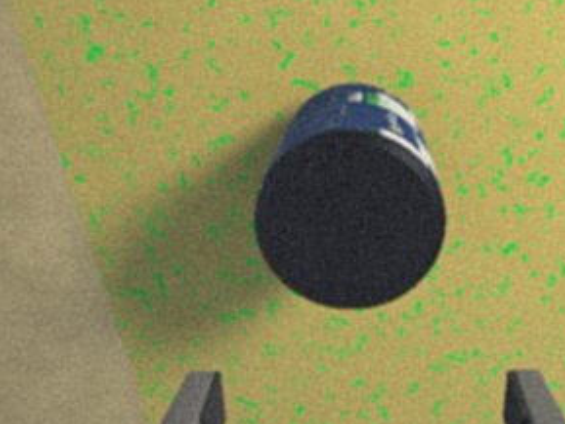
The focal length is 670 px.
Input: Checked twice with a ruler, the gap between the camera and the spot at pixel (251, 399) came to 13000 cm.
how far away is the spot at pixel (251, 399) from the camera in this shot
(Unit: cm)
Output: Roughly 41.8 cm. The 13000 cm figure must have the wrong number or unit.
